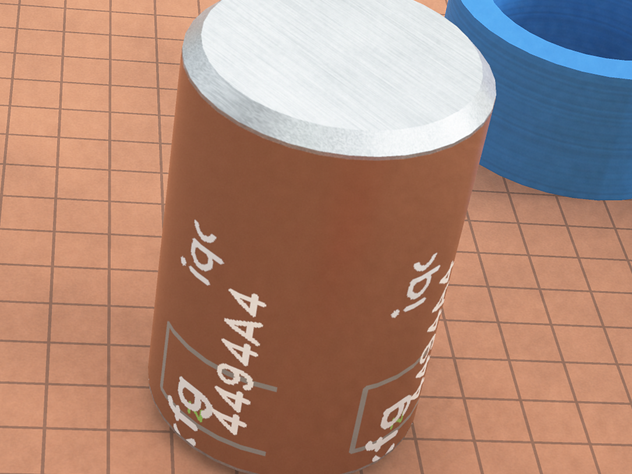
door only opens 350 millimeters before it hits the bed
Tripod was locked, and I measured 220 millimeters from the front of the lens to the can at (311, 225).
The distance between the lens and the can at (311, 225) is 220 millimeters.
